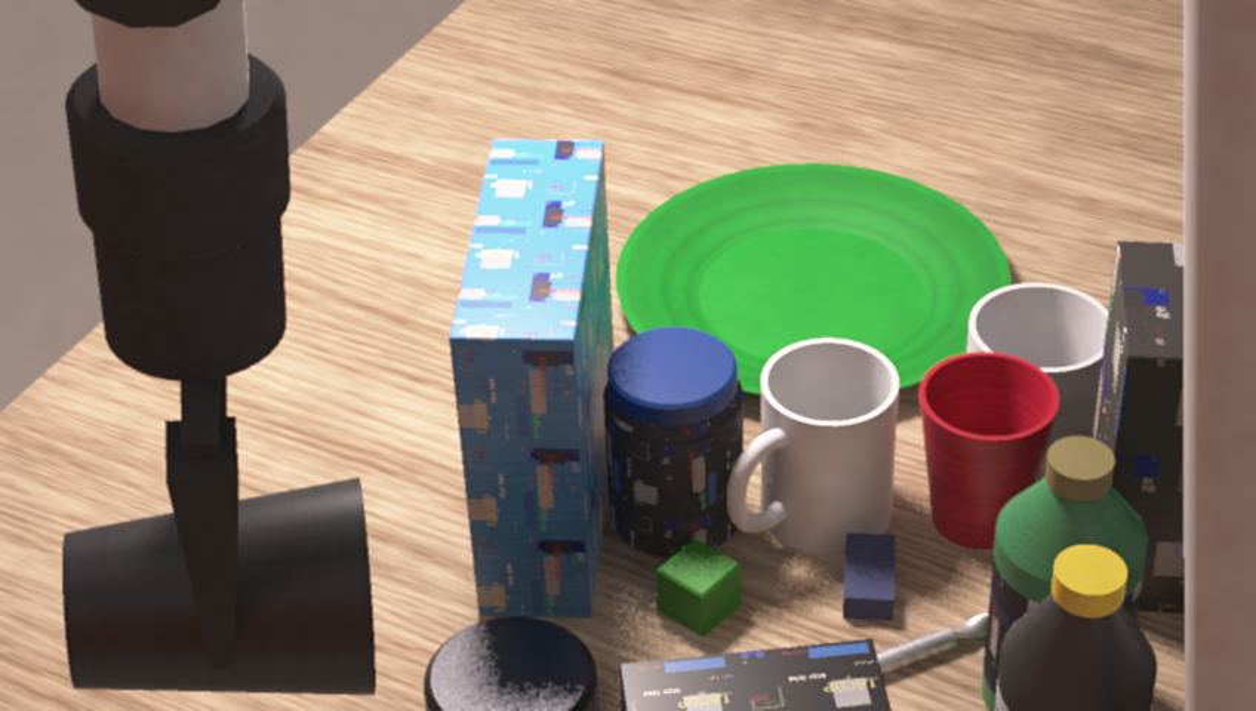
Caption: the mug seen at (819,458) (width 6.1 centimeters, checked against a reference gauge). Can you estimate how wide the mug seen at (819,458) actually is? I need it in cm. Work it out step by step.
Real size = 6.1 cm (given)
No estimate is needed, so the answer is 6.1 cm.
